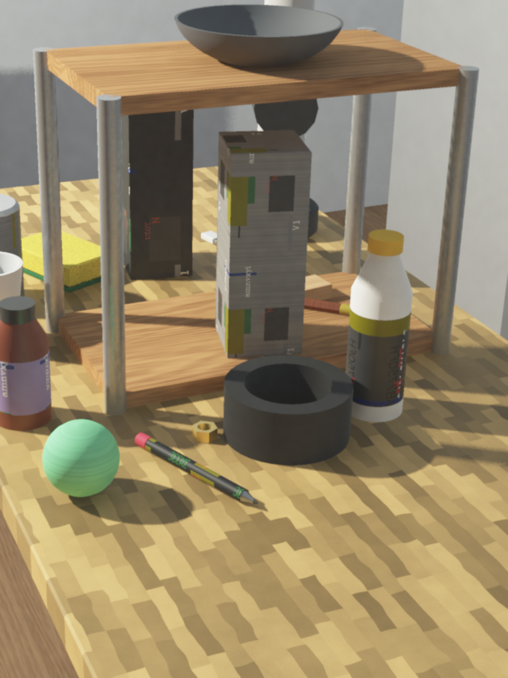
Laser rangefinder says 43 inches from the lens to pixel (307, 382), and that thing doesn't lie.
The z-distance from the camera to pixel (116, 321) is 42 inches.
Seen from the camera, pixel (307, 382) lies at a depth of 43 inches.
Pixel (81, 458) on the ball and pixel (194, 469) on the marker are 4 inches apart.
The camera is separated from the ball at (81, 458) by 37 inches.
